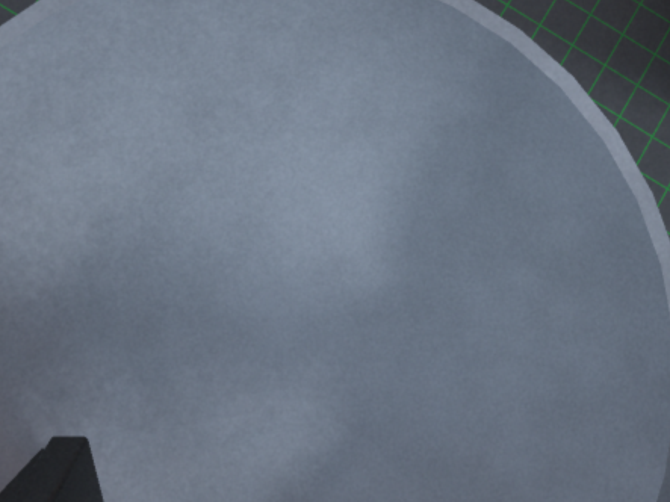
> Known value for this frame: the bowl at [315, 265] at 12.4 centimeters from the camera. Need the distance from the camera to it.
12.4 centimeters
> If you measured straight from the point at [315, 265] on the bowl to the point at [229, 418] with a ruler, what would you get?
3 centimeters
